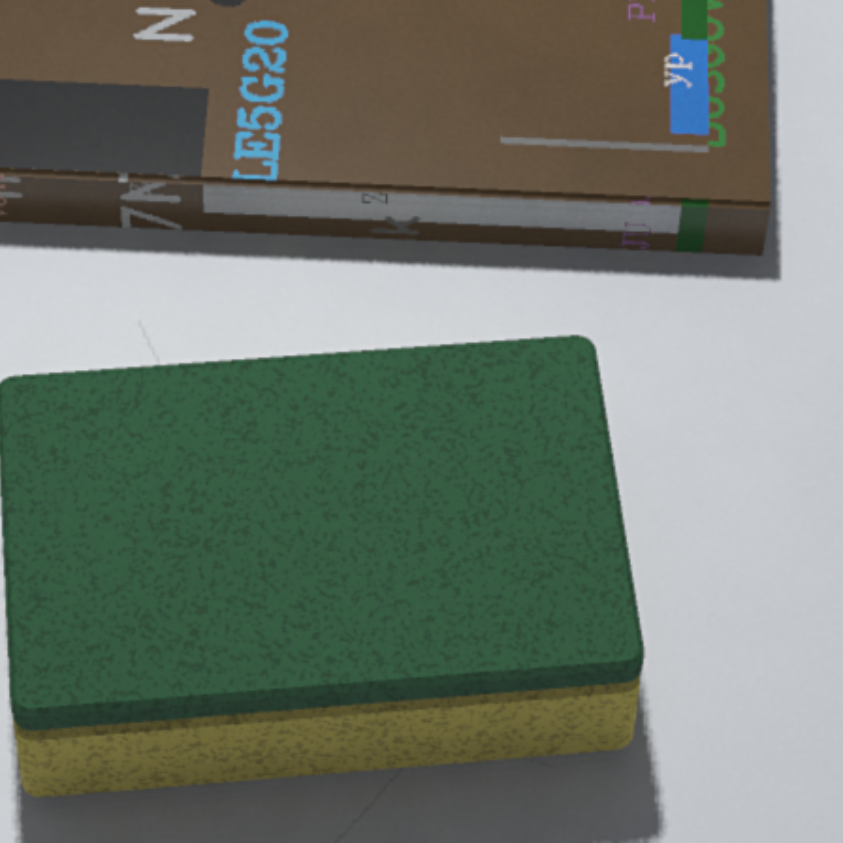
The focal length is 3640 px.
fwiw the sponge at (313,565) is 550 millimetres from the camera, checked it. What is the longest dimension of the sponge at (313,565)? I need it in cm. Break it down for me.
Depth = 55.0 cm (from the question)
Opposite edges: (6, 588), (625, 538)
Size in the image = √((625 − 6)² + (588 − 538)²) = 621 px
Real size = depth × size in the image ÷ focal length = 55.0 × 621 ÷ 3640 = 9.4 cm
